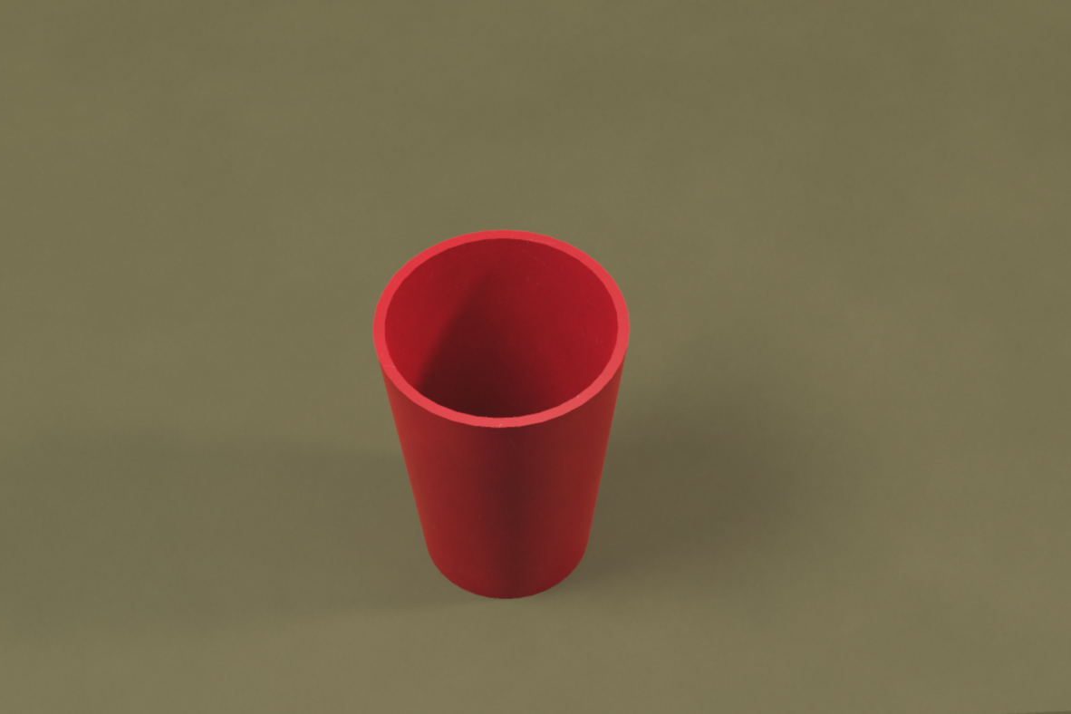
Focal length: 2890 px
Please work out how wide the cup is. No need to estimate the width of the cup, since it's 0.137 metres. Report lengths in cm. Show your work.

True span: about 13.7 cm (your figure)
There's nothing to calculate: the width is 13.7 cm.
